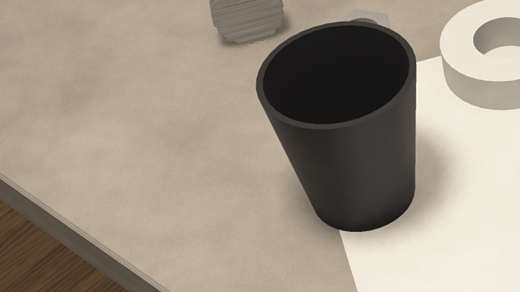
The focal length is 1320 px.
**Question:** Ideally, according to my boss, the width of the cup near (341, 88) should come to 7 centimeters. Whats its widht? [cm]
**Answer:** roughly 6.2 cm

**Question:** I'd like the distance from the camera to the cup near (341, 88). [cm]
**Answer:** roughly 61 cm

